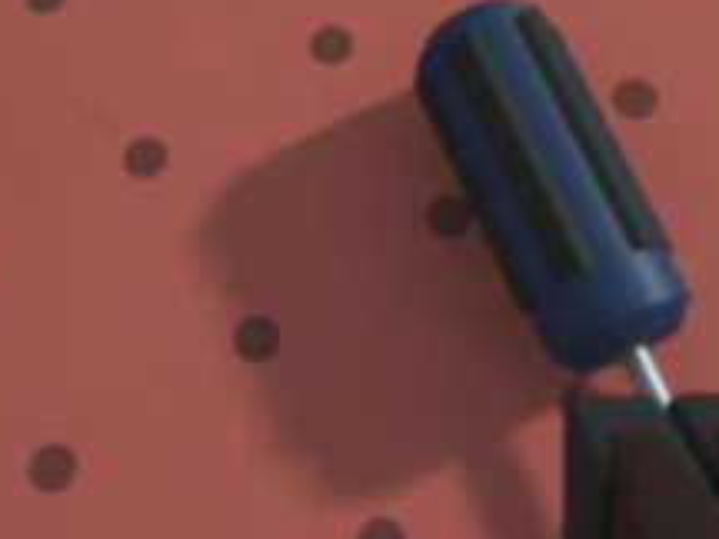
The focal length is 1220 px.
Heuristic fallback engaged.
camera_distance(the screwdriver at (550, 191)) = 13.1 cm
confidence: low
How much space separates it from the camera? 15.5 cm
